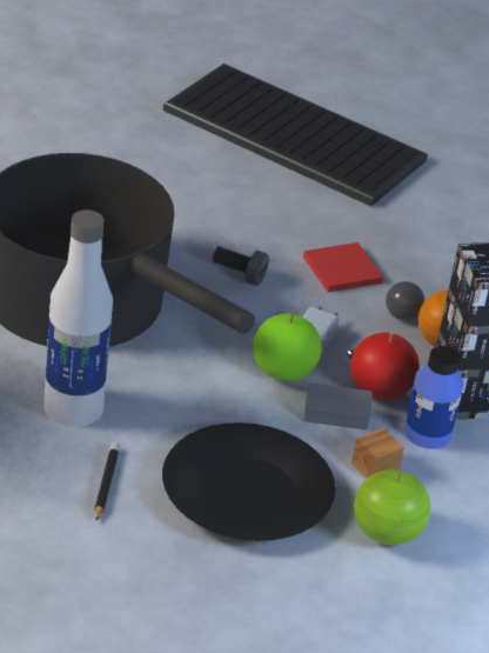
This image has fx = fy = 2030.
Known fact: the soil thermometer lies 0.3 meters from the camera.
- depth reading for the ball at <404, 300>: 2.2 meters.
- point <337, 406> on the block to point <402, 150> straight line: 0.5 meters.
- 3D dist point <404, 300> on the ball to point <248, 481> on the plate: 0.3 meters.
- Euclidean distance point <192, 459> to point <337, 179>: 0.5 meters.
